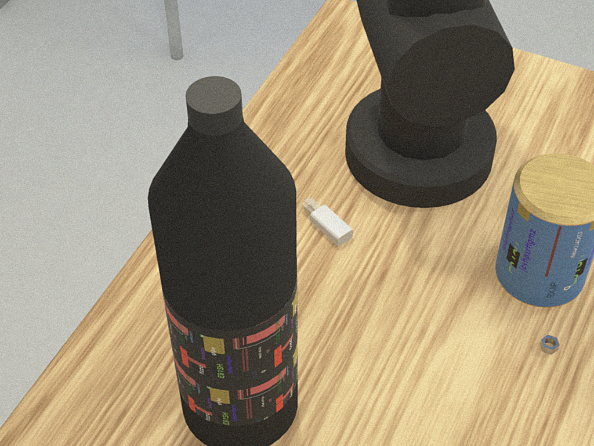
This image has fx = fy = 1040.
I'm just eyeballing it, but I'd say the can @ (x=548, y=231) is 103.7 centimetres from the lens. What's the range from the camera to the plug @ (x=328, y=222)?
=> approximately 89.5 centimetres
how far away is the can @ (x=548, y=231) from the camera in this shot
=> approximately 77.7 centimetres
